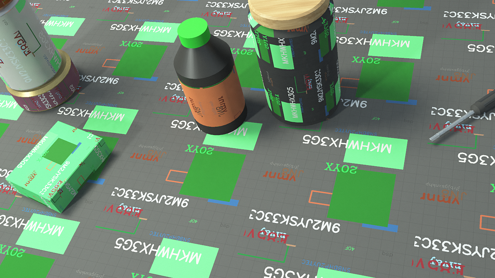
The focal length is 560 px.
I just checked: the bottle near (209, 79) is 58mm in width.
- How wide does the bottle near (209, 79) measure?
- 58mm
